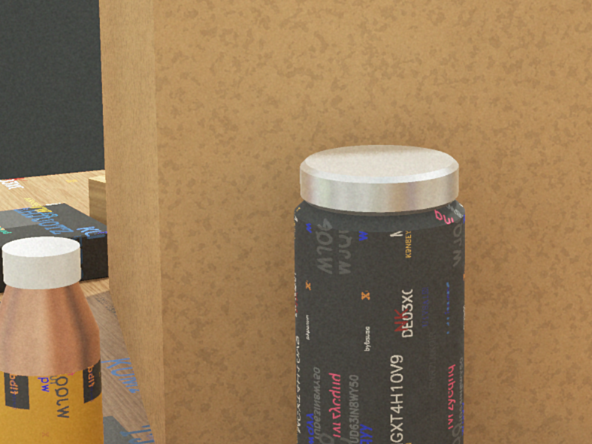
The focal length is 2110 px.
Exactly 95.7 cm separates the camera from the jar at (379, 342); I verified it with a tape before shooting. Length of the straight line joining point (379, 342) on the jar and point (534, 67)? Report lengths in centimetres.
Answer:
roughly 17.9 cm
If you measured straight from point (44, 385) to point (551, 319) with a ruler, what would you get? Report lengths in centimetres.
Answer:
roughly 26.9 cm
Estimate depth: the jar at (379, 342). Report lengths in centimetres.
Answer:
95.7 cm
